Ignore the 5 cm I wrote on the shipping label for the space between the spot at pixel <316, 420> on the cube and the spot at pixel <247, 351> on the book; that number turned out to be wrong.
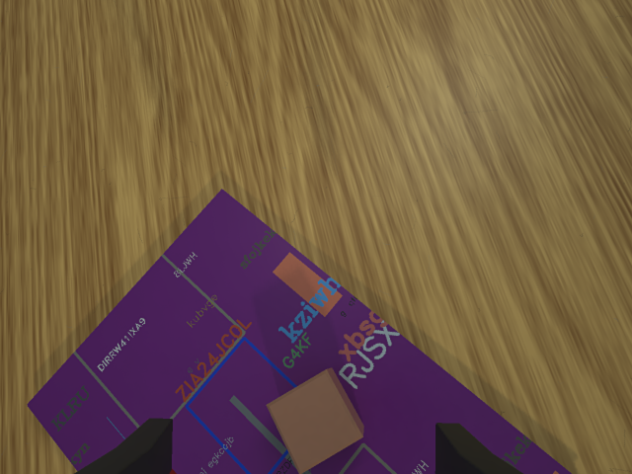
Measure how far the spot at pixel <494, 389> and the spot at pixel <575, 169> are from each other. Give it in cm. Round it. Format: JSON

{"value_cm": 13}

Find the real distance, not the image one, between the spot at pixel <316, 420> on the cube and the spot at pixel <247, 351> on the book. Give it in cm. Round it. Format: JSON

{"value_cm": 6}

